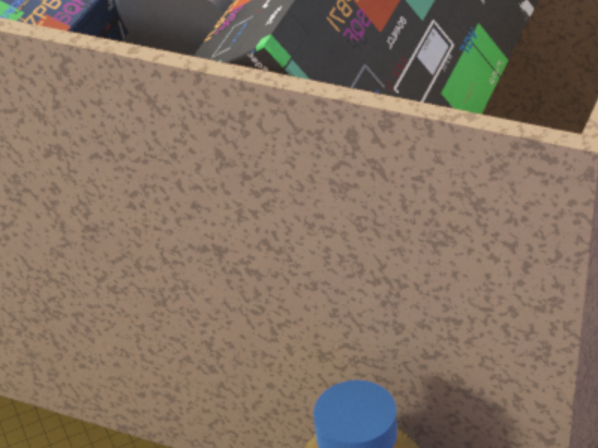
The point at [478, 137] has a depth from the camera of 0.383 m.
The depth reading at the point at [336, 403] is 0.438 m.
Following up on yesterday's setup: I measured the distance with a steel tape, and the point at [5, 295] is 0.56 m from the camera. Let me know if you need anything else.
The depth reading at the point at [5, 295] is 0.56 m.
